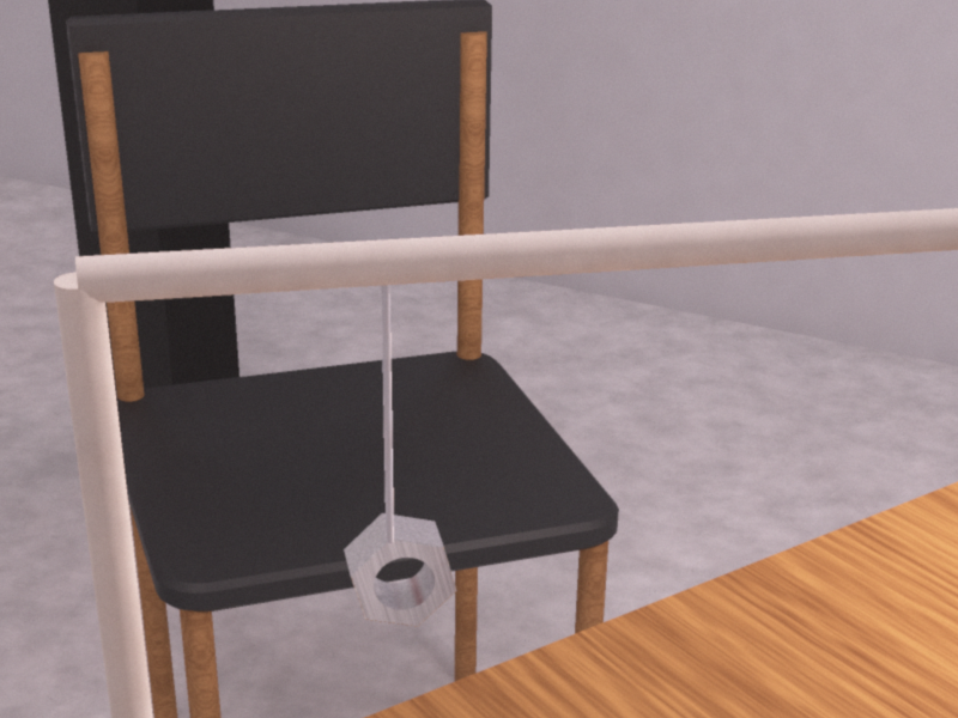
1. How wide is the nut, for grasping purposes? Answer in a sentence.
It's about 2.6 cm across.
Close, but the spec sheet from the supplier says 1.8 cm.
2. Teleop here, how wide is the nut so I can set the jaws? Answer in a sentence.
No need to estimate: it's 1.8 cm.
